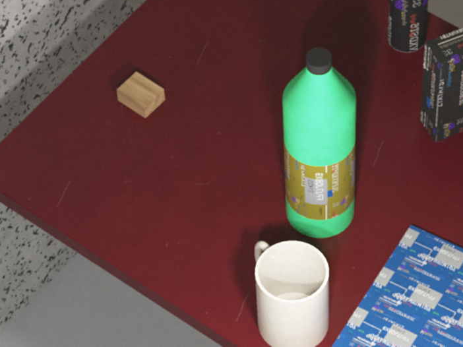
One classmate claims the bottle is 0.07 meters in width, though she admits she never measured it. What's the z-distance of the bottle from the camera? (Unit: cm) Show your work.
Actual size ≈ 8.6 cm
Edges: (283, 142), (355, 142)
Size in pixels = 355 − 283 = 72 px
Focal length ≈ 1990 px
Depth = focal length × actual size ÷ size in pixels = 1990 × 8.6 ÷ 72 = 237.7 cm
